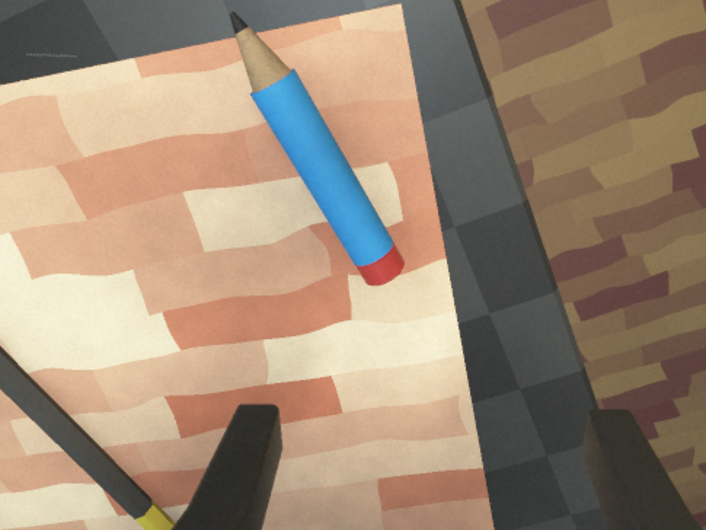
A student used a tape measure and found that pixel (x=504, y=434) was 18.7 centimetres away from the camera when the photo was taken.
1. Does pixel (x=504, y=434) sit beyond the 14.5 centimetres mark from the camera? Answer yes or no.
yes
